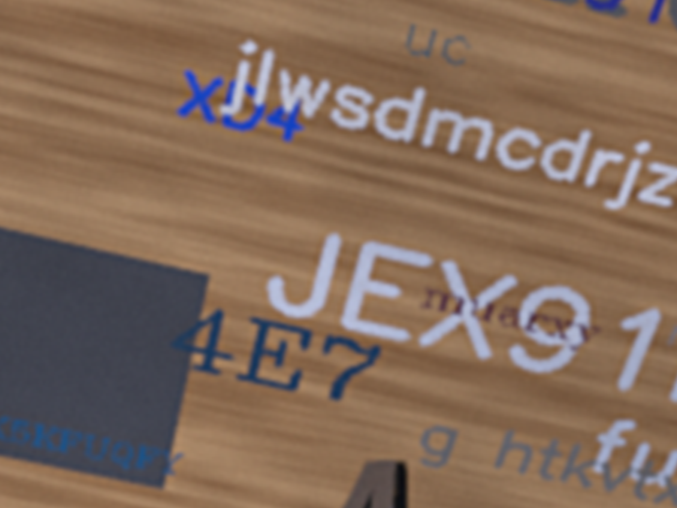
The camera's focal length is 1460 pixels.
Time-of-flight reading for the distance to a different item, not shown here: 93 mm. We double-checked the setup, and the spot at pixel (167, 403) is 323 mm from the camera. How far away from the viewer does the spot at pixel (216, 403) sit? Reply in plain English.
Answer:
322 mm from the camera.
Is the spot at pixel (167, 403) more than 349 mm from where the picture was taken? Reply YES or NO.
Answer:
NO
